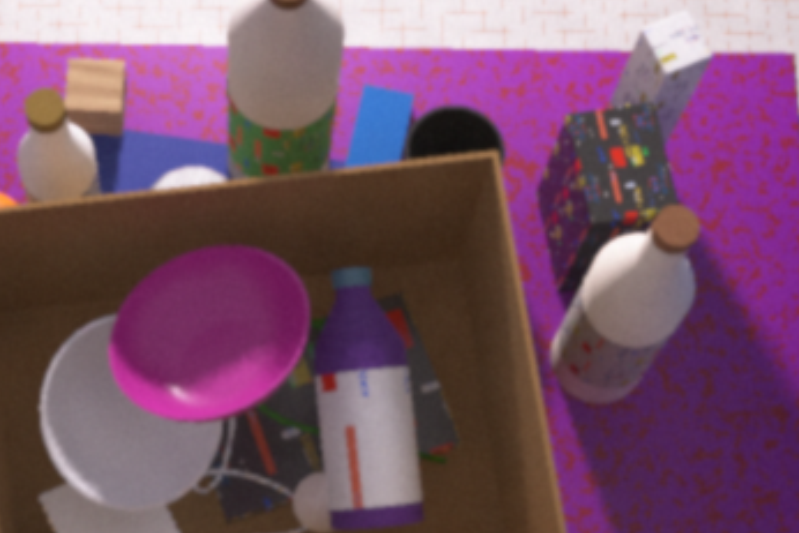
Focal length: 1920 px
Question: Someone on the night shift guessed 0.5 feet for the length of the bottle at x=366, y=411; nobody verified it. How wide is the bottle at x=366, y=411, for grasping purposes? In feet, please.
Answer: roughly 0.2 feet

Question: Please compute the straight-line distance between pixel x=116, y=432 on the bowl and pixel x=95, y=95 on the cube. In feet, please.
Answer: roughly 1.1 feet

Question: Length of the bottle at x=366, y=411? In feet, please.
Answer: roughly 0.6 feet

